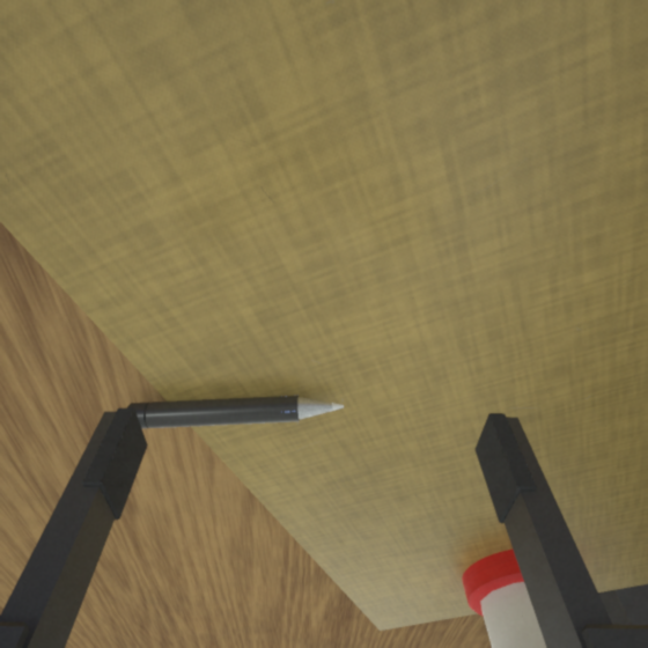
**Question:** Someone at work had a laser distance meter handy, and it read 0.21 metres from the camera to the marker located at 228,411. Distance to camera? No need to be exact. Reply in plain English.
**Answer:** From what you told me, 0.21 metres.

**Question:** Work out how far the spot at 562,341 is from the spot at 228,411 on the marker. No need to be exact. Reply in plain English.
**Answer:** I get 0.16 metres.

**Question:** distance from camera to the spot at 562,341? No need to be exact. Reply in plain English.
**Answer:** It's 0.2 metres away.

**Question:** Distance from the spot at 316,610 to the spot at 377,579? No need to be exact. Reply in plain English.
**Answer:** I get 0.09 metres.

